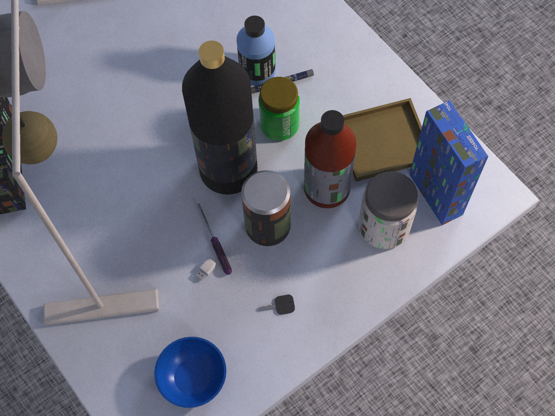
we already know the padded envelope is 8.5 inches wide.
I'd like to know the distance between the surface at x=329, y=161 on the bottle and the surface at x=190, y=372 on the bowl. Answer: 13.5 inches
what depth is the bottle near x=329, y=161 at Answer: 46.7 inches
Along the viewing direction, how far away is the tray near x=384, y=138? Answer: 53.6 inches
